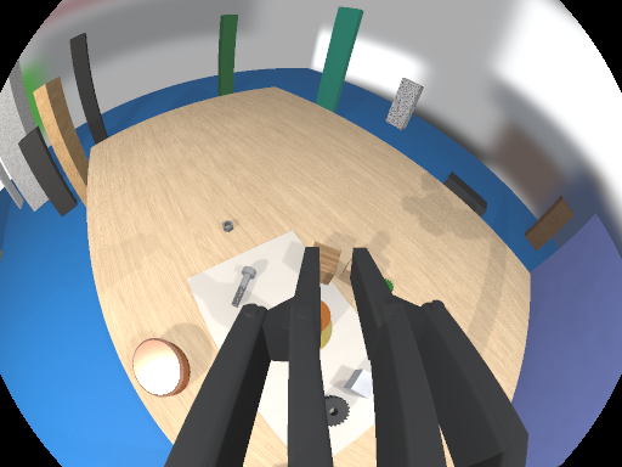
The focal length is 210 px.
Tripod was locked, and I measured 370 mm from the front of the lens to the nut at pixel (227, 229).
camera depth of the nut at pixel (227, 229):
370 mm.
